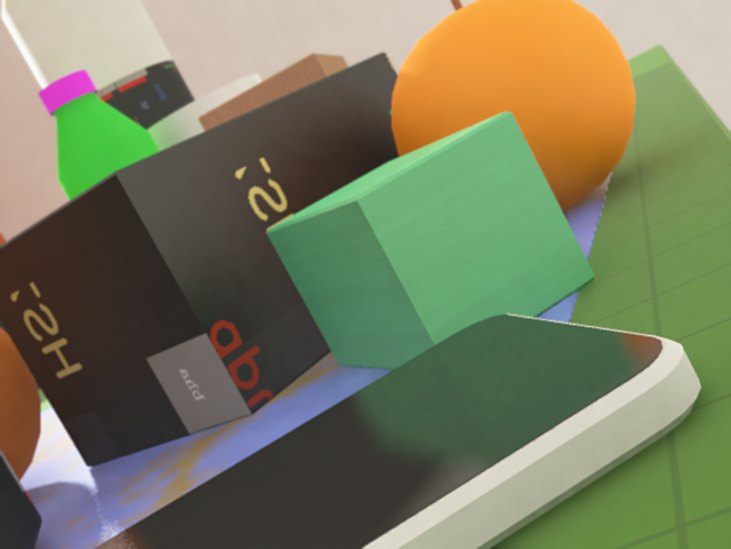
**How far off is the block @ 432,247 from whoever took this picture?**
Measured from the camera, the block @ 432,247 is 203 millimeters away.

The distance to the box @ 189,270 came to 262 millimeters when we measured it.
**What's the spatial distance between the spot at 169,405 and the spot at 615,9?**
The vector from the spot at 169,405 to the spot at 615,9 has a length of 3575 millimeters.

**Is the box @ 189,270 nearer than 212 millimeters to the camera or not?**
No

